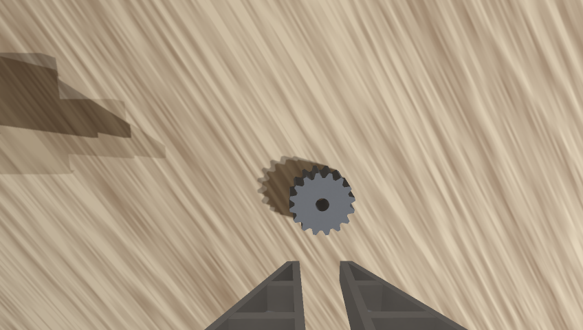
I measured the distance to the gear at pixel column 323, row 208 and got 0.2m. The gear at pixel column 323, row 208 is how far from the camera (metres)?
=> 0.2 metres.
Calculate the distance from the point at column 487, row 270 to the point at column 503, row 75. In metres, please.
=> 0.126 metres.
